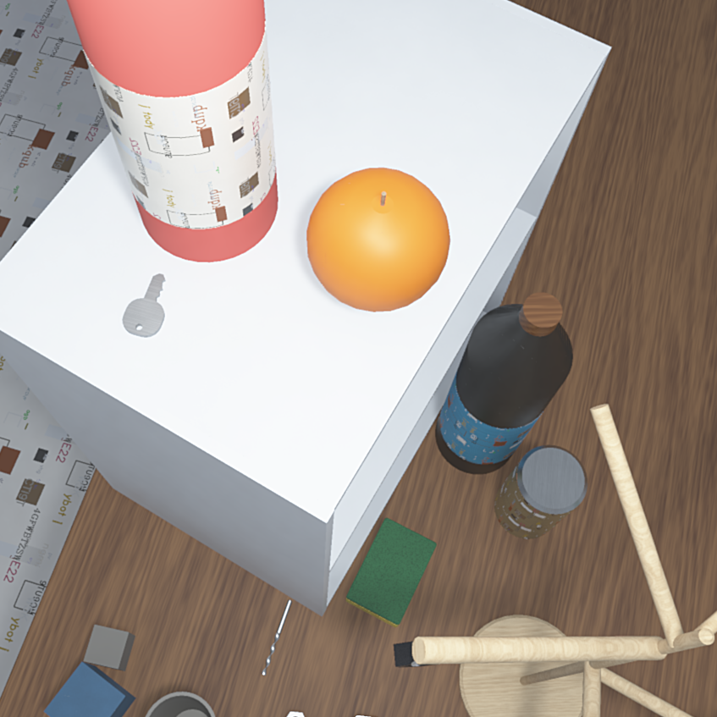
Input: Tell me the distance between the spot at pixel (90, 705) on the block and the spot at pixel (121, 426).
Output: Approximately 36 centimetres.
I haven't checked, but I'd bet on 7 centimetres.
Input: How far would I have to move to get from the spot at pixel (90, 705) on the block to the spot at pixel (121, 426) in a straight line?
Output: Approximately 36 centimetres.
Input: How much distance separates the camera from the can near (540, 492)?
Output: Approximately 82 centimetres.
